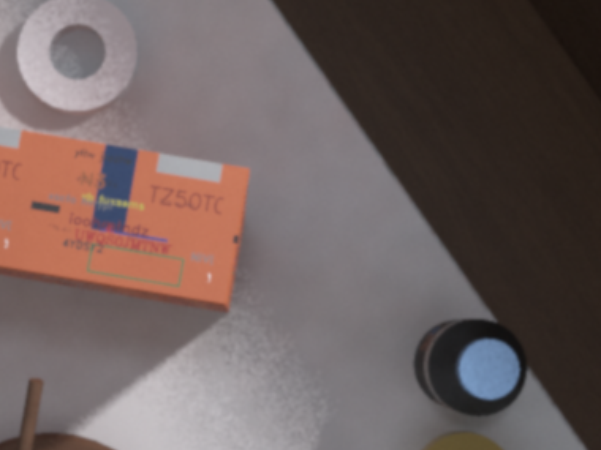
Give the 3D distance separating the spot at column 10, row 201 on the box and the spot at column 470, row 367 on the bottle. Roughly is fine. 0.28 m.
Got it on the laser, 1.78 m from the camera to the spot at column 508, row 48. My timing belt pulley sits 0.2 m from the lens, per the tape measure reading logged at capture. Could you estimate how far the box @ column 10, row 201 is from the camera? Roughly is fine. 0.66 m.
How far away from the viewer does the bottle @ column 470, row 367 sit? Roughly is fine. 0.84 m.
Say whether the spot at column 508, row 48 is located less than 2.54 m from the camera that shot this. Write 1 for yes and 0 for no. 1
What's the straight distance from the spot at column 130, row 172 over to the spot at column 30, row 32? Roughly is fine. 0.3 m.
